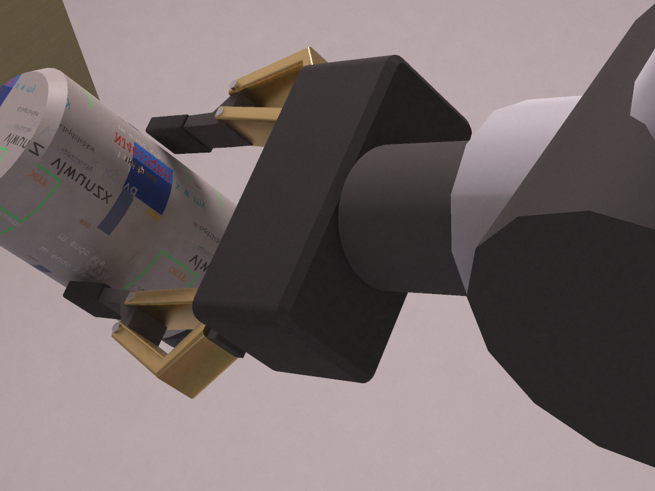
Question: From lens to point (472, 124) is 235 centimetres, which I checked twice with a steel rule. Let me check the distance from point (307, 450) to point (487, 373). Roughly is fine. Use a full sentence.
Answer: Between point (307, 450) and point (487, 373), the distance is 29 centimetres.

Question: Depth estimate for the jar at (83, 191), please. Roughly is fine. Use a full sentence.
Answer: Measured from the camera, the jar at (83, 191) is 54 centimetres away.

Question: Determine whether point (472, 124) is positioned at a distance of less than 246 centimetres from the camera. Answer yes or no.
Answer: yes

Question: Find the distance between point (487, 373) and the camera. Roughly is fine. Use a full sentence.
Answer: The z-distance from the camera to point (487, 373) is 195 centimetres.

